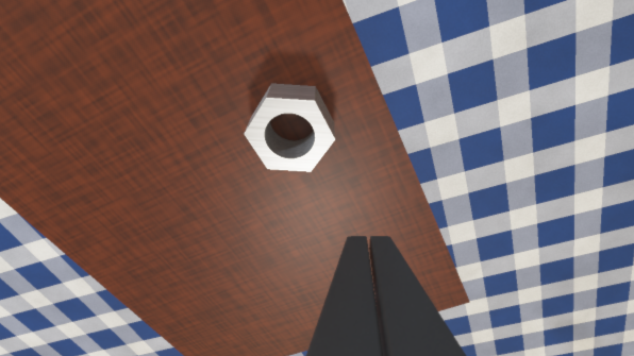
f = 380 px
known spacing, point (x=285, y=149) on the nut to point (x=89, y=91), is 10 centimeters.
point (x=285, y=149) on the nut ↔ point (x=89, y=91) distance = 10 centimeters.
